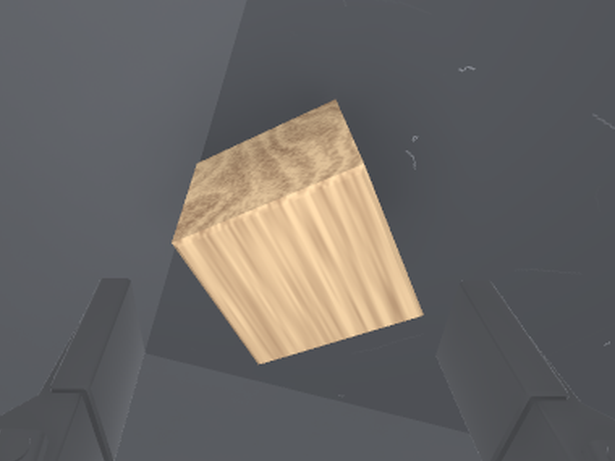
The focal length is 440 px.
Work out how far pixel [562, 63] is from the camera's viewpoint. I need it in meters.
around 0.157 meters
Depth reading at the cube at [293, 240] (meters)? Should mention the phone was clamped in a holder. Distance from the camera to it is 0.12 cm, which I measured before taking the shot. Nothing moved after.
That 0.12 cm doesn't fit this picture. I'd estimate 0.119 meters.
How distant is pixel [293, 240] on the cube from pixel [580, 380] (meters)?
around 0.207 meters
